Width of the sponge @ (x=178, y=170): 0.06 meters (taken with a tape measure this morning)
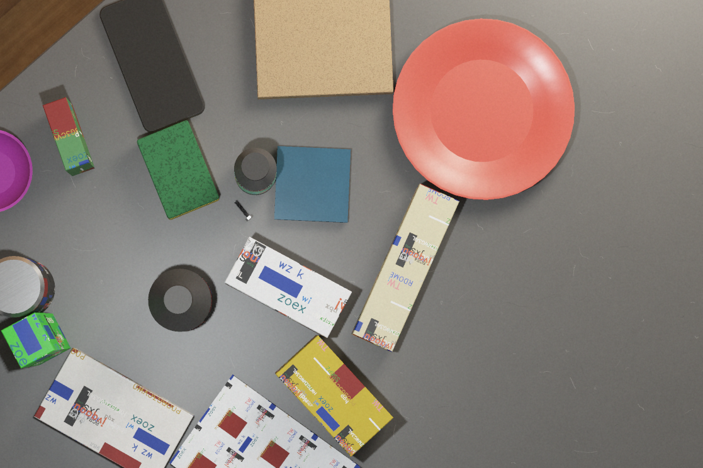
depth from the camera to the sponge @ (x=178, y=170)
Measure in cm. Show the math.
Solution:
Real size ~ 6.0 cm (given)
Edges: (152, 180), (203, 159)
Apparent size = sqrt((203 - 152)**2 + (180 - 159)**2) = 55 px
Focal length ~ 2010 px
Distance from the camera = focal length * real size / apparent size = 2010 * 6.0 / 55 = 219.3 cm
